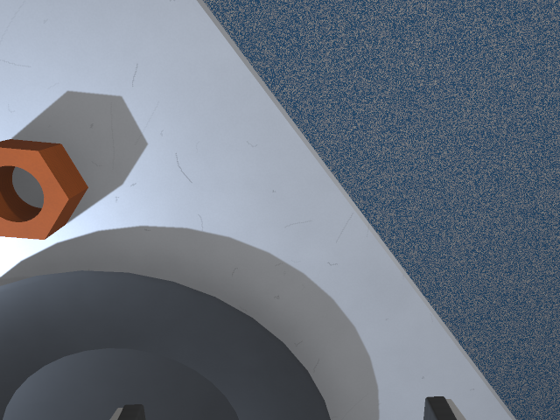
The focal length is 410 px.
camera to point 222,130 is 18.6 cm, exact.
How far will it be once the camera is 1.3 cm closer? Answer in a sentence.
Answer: It works out to 17.3 cm.
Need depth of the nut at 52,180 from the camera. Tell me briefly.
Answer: 16.9 cm from the camera.
